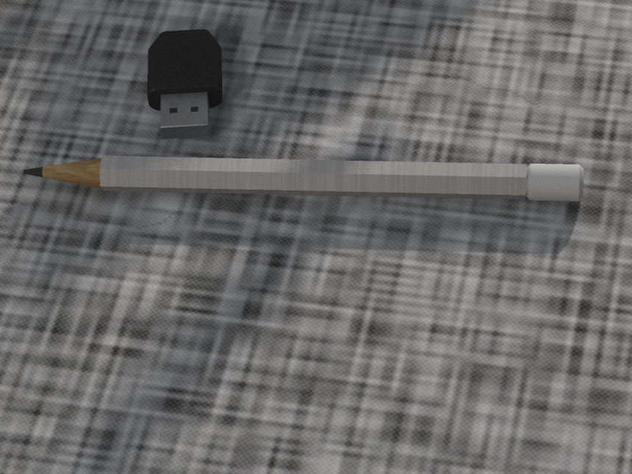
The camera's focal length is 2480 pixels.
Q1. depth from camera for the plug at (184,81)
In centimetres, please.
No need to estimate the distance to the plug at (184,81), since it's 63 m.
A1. Roughly 62.7 cm. The 63 m figure must have the wrong number or unit.

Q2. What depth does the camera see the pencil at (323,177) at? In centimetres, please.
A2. 60.2 cm

